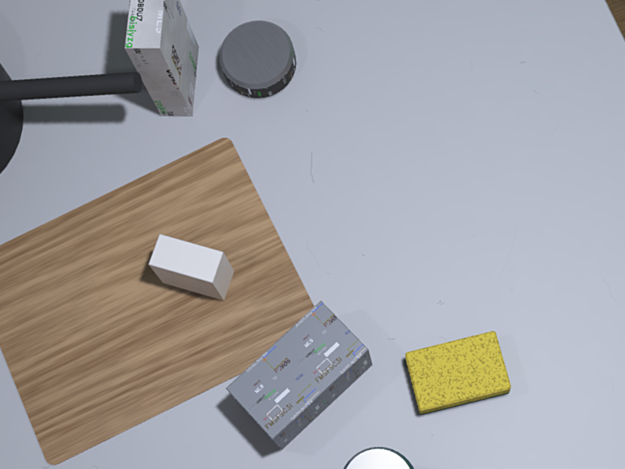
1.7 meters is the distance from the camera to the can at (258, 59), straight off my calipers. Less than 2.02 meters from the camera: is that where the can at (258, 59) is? yes
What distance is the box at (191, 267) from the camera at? Depth: 1.57 meters.
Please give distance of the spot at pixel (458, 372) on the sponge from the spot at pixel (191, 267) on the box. Straight line: 0.36 meters.
